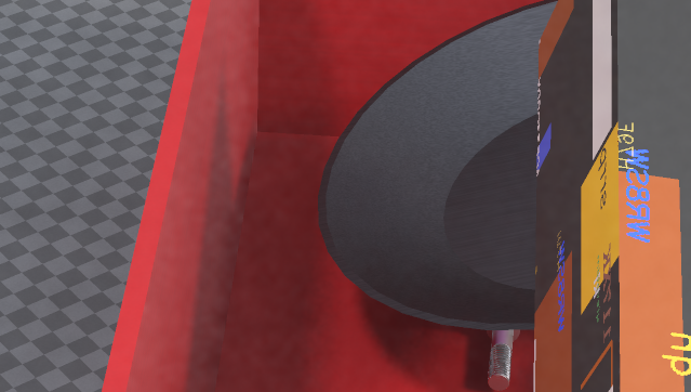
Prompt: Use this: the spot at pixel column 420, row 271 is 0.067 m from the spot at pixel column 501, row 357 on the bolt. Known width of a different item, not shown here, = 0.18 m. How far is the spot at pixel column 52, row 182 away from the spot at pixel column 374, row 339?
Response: 0.177 m

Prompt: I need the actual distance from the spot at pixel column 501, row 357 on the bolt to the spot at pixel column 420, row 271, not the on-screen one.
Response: 0.067 m

